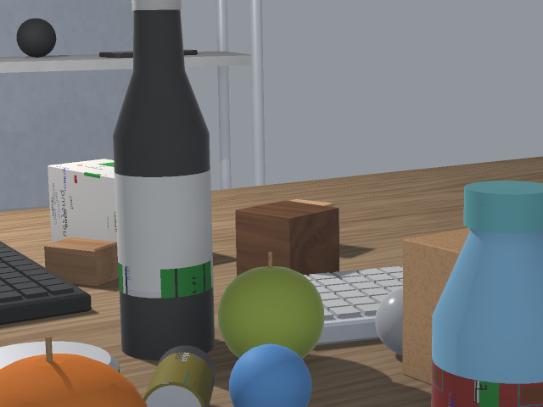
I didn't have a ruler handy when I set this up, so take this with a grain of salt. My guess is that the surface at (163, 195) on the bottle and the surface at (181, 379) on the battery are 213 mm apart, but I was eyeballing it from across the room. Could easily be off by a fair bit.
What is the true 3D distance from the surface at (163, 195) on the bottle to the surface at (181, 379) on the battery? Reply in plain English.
The 3D distance between the surface at (163, 195) on the bottle and the surface at (181, 379) on the battery comes to 150 mm.
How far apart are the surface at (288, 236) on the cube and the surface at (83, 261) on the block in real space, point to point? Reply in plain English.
Measured point to point, the surface at (288, 236) on the cube and the surface at (83, 261) on the block are 166 mm apart.
